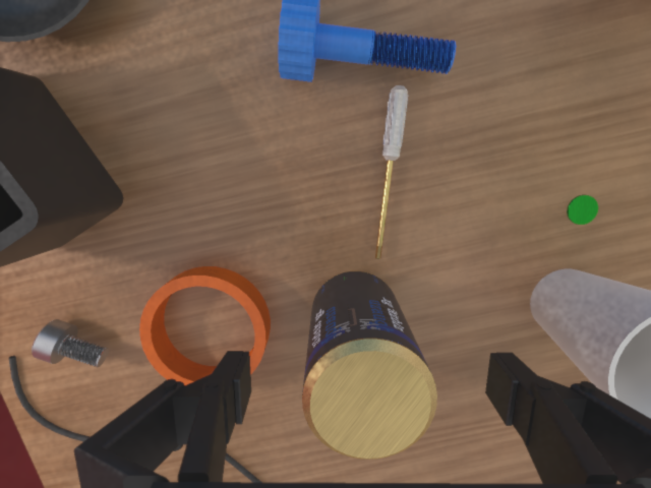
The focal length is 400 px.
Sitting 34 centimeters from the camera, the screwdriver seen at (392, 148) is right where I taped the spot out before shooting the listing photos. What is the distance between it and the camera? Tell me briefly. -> Using the given value, 34 centimeters.
